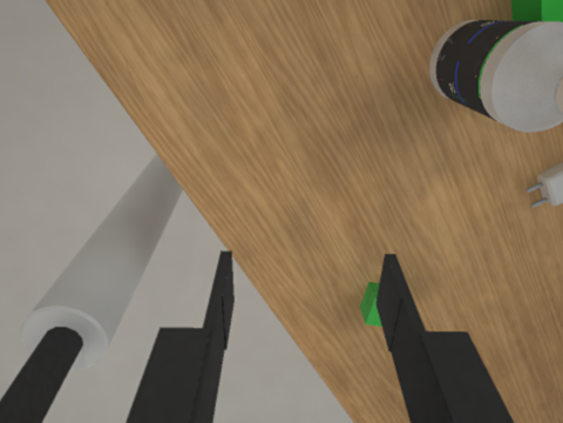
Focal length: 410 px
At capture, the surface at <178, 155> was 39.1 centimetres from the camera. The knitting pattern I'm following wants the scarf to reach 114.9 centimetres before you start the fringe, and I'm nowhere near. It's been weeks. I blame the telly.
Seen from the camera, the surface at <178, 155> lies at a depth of 39.1 centimetres.
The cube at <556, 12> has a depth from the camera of 30.7 centimetres.
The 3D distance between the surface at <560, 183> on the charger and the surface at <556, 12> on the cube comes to 16.4 centimetres.
